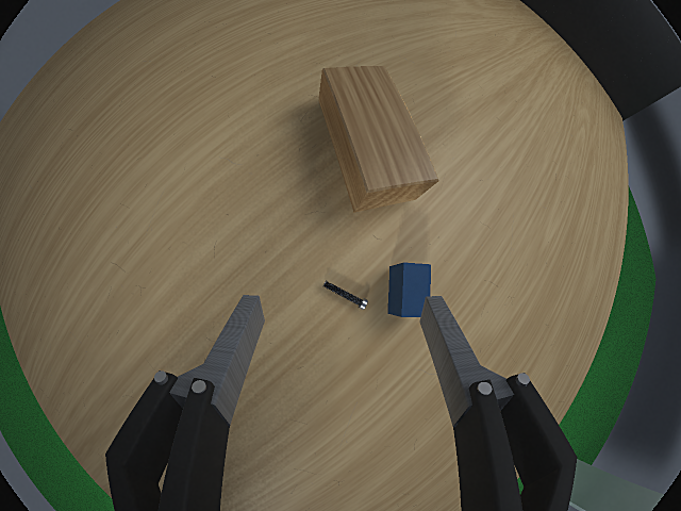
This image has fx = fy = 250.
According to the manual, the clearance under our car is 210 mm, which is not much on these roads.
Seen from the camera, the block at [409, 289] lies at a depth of 144 mm.
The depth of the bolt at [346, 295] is 158 mm.
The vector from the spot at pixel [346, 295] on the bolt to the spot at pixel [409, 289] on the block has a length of 40 mm.
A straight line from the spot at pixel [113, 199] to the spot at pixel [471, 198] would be 305 mm long.
